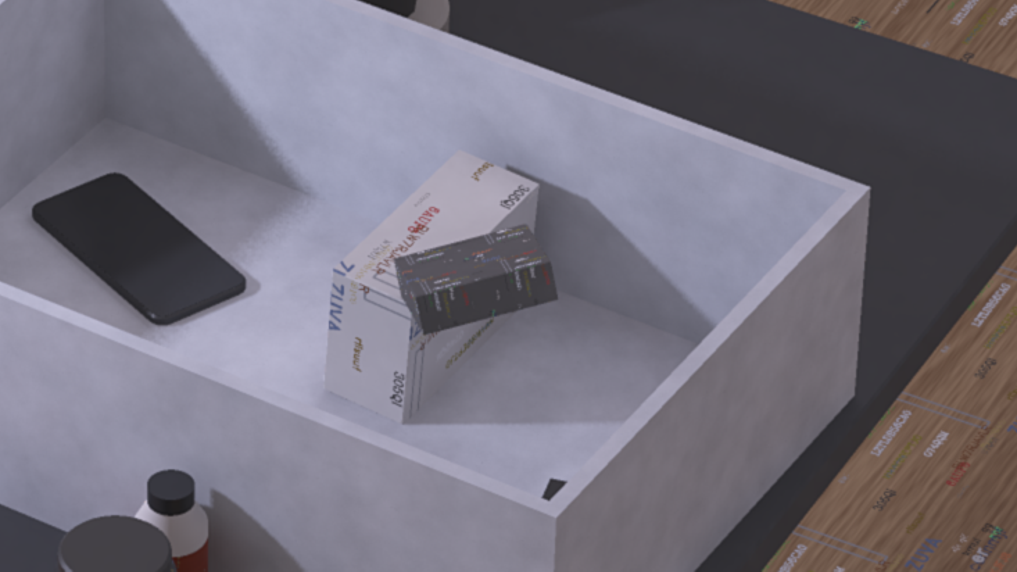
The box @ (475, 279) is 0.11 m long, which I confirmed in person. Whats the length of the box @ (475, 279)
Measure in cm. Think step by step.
Actual size = 11.0 cm, as given
There's nothing to calculate: the length is 11.0 cm.
